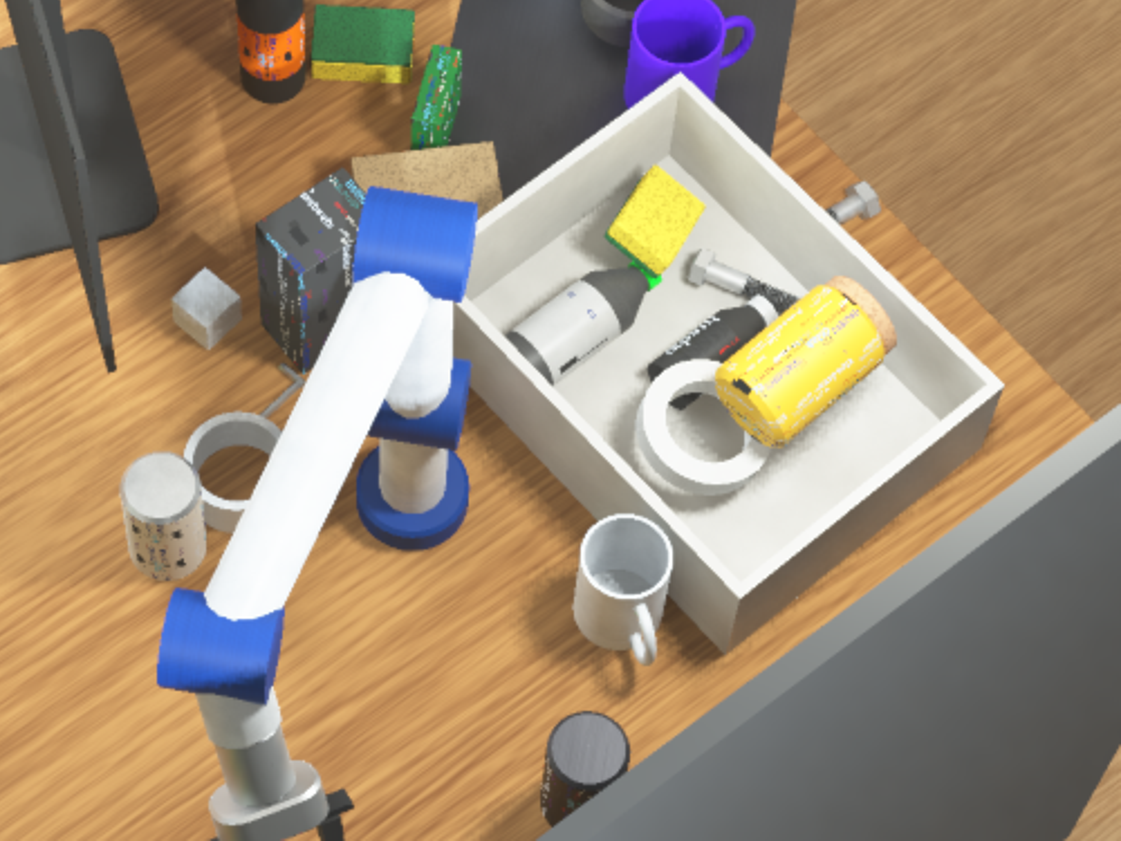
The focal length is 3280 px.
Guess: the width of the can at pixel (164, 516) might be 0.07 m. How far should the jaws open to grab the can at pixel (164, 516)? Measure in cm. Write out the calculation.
Distance from the camera ≈ 267.6 cm
Edge pixels: (123, 520), (201, 511)
Size in the image = √((201 − 123)² + (520 − 511)²) = 79 px
True size = distance from the camera × size in the image ÷ focal length = 267.6 × 79 ÷ 3280 = 6.4 cm
